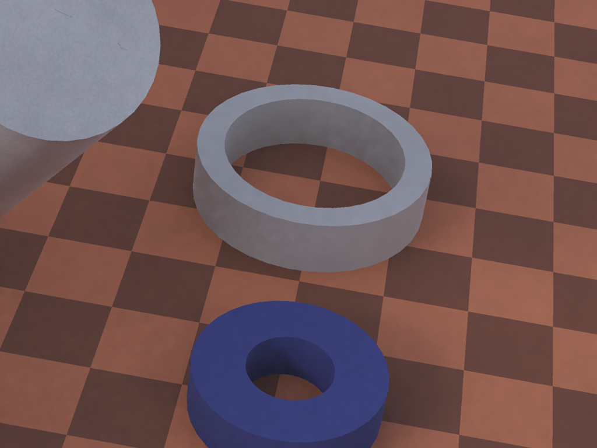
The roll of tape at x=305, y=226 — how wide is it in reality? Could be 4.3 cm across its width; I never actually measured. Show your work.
Distance from the camera ≈ 61.9 cm
Opposite edges: (195, 161), (427, 194)
Size in the image = √((427 - 195)² + (194 - 161)²) = 234 px
Focal length ≈ 1510 px
True size = distance from the camera × size in the image / focal length = 61.9 × 234 / 1510 = 9.6 cm
